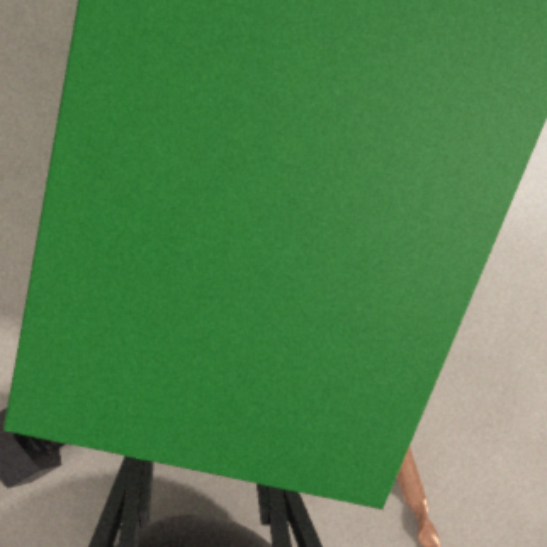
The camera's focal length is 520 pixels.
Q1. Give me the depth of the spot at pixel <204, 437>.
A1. I'd say 6.4 cm.

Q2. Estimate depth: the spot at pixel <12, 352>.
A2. Close to 13.3 cm.

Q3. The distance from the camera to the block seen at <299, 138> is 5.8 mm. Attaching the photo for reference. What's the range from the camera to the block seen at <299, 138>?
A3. 5.8 mm can't be right. It looks like about 5.8 cm.

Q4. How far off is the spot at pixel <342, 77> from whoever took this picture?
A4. Approximately 5.8 cm.

